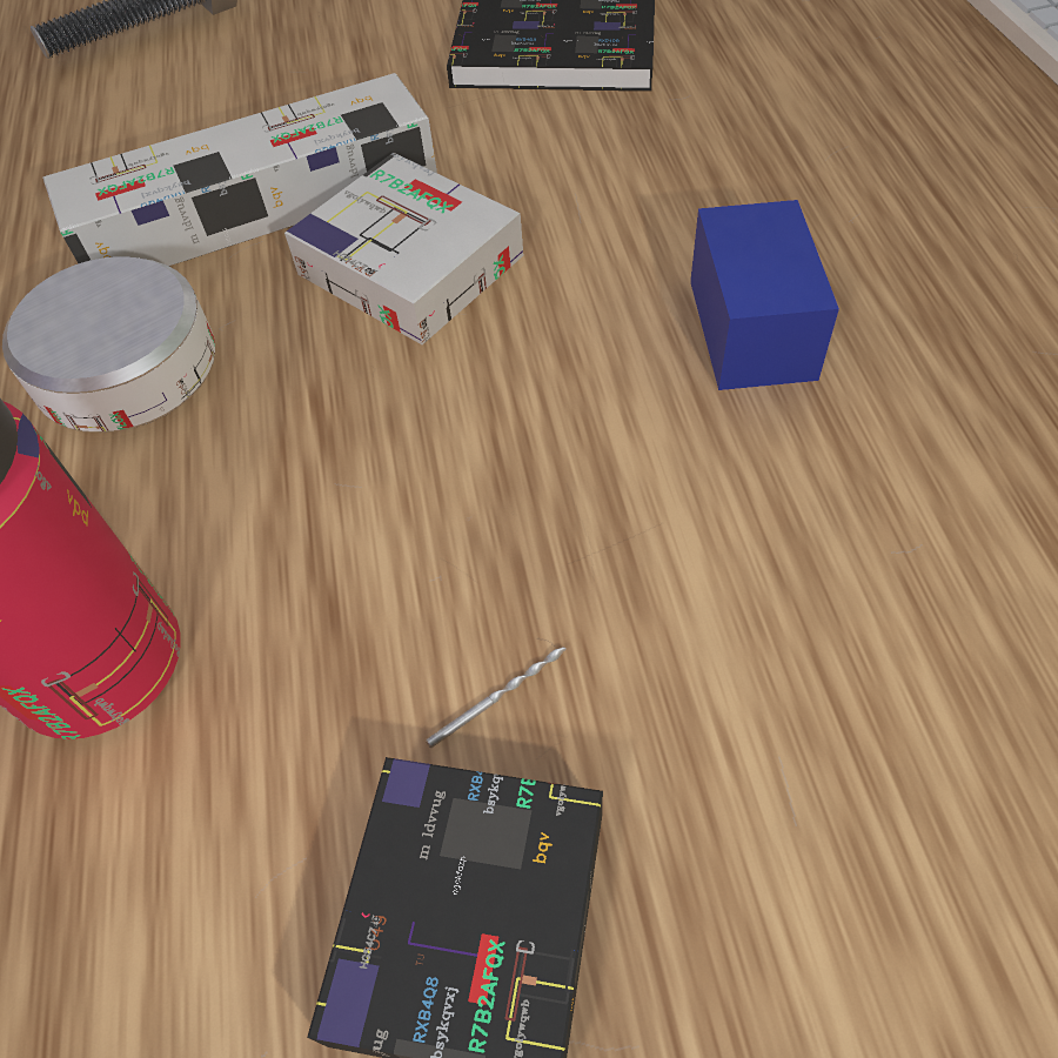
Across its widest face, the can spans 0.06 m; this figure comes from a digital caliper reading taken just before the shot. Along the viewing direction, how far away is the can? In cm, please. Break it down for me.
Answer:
True span = 6.0 cm (as stated)
Endpoints: (24, 387), (198, 300)
Span in the image = sqrt((198 - 24)^2 + (387 - 300)^2) = 195 px
Focal length ≈ 960 px
Distance = focal length * true span / span in the image = 960 * 6.0 / 195 = 29.5 cm
